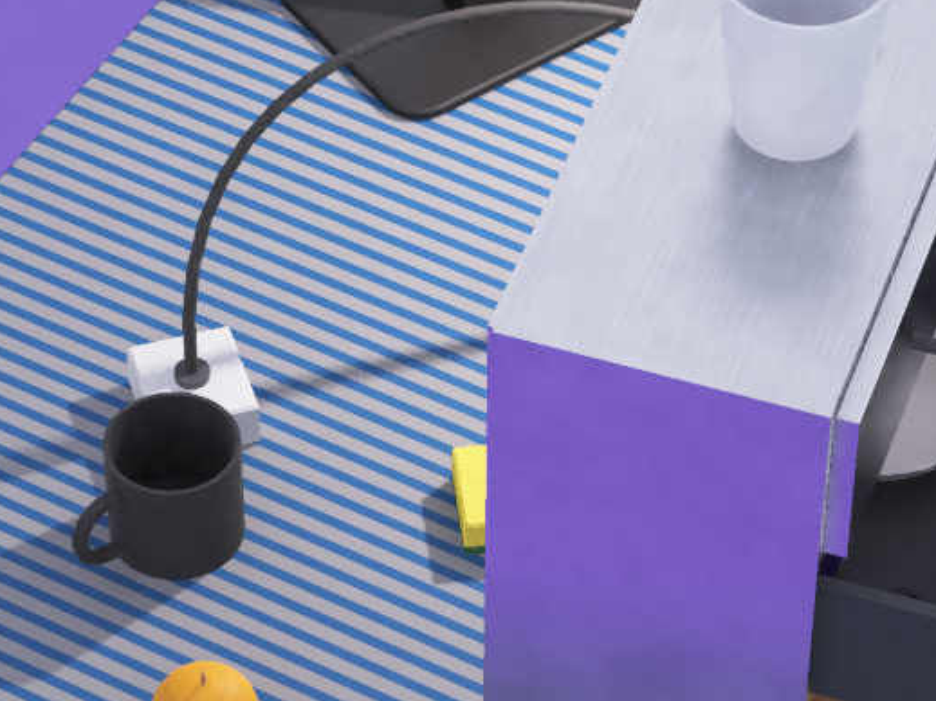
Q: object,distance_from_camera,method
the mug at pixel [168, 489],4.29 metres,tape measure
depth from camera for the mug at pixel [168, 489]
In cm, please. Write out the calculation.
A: Distance from the camera ≈ 429.0 cm (as stated)
Answer: 429.0 cm
